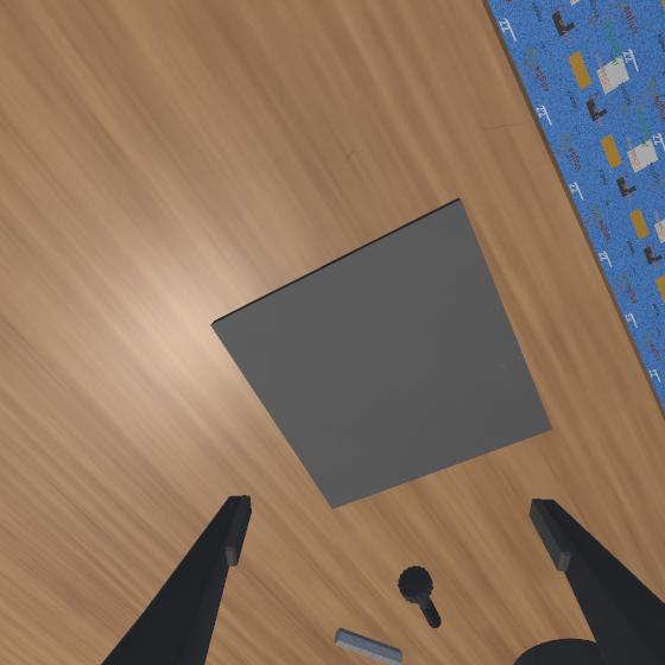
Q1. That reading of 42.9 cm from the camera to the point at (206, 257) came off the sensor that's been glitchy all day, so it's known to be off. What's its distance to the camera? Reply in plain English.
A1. Somewhere near 14.2 cm.

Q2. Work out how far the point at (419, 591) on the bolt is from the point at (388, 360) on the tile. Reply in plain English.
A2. Straight line: 10.3 cm.

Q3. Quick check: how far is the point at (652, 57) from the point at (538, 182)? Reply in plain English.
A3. It's about 109.2 cm.

